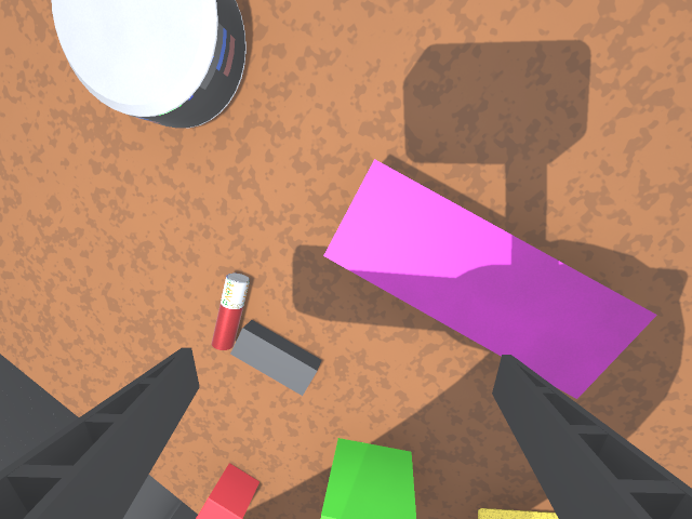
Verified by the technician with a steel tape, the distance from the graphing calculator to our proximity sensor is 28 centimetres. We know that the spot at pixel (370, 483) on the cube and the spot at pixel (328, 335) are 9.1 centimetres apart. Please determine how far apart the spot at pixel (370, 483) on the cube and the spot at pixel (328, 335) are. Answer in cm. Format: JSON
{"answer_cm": 9.1}
